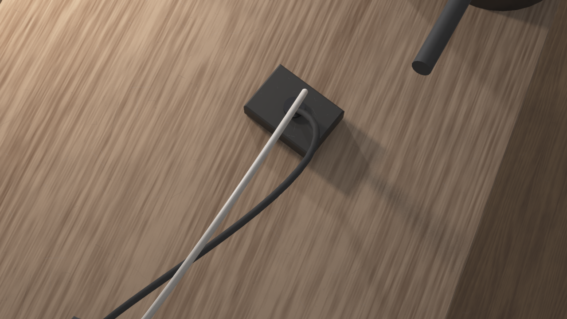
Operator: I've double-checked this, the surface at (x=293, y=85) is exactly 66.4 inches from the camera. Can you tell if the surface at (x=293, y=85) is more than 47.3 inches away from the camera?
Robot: yes
